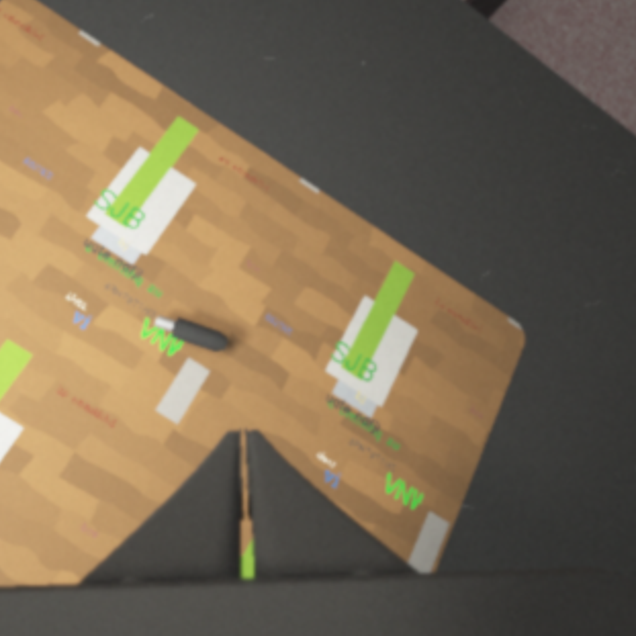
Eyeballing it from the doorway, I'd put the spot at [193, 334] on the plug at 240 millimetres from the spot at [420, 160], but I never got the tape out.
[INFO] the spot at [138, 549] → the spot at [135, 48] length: 392 millimetres
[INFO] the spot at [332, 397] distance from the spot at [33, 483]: 211 millimetres
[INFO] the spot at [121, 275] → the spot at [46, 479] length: 142 millimetres
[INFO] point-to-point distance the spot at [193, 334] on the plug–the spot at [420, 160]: 255 millimetres
